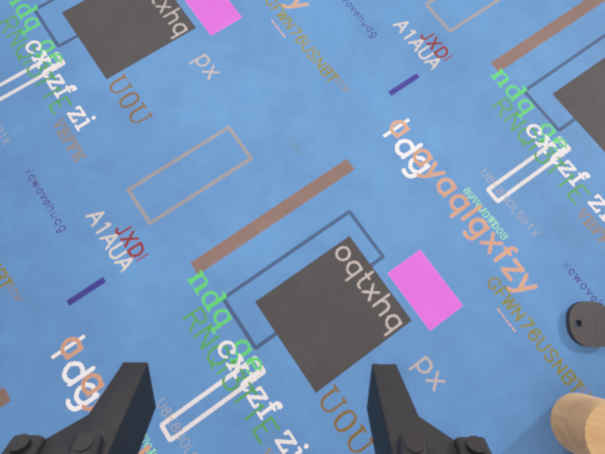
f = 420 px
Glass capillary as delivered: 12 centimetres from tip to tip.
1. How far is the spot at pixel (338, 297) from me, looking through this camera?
Depth: 25 centimetres.
